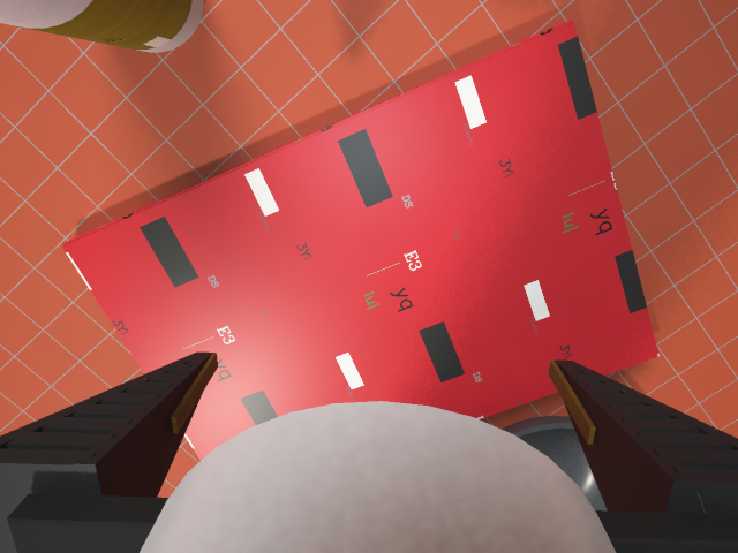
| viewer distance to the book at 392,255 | 227 mm. |
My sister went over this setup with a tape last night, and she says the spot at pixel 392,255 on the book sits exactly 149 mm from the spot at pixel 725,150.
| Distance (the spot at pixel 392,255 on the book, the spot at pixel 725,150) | 149 mm. |
